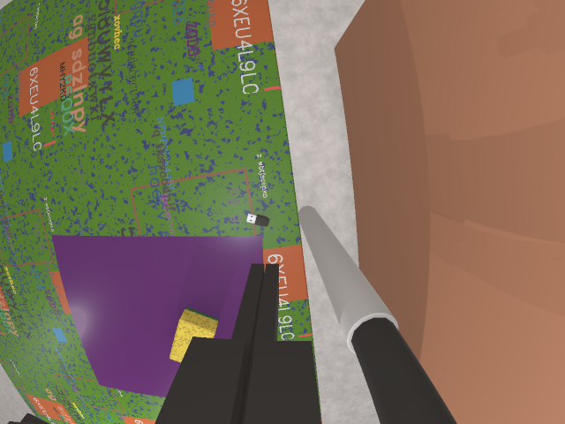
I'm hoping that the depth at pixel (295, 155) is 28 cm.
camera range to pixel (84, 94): 35 cm
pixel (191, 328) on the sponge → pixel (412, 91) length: 66 cm
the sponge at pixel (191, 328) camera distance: 38 cm
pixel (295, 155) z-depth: 125 cm
